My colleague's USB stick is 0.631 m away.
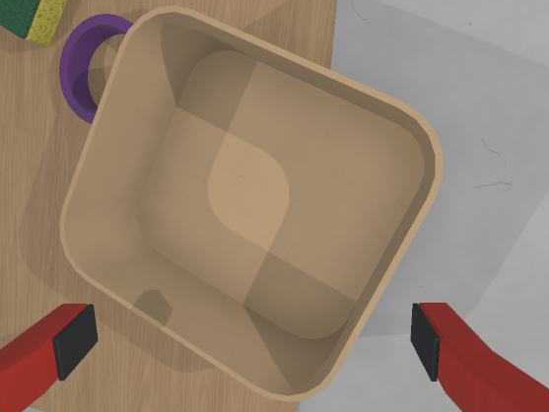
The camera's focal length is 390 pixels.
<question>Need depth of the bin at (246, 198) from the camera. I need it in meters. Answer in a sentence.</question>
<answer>The bin at (246, 198) sits about 0.332 m away.</answer>
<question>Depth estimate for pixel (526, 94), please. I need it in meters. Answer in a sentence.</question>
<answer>It's about 0.268 m away.</answer>
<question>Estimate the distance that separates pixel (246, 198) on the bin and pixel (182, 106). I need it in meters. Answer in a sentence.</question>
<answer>My estimate is 0.098 m.</answer>
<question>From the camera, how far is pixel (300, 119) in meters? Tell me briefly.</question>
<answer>Around 0.312 m.</answer>
